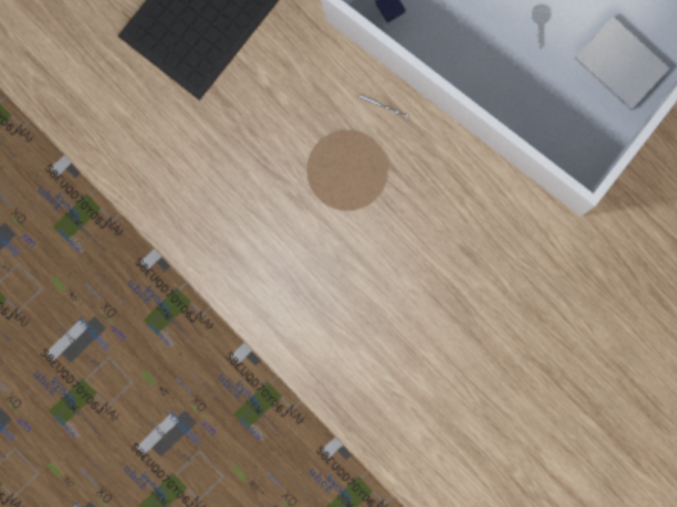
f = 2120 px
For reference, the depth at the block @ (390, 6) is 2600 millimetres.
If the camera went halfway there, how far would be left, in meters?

1.3

